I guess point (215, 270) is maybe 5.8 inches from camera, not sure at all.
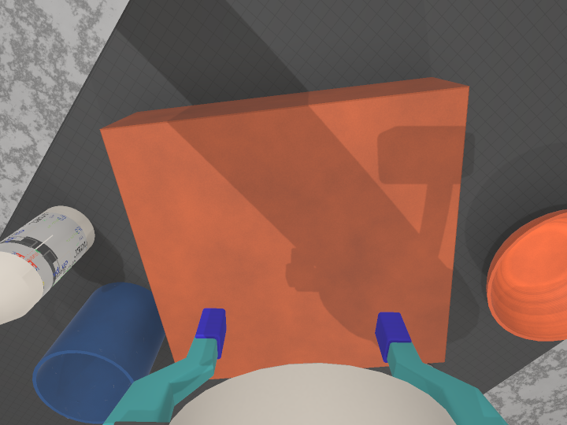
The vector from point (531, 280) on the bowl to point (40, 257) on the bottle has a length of 16.9 inches.
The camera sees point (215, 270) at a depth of 11.1 inches.
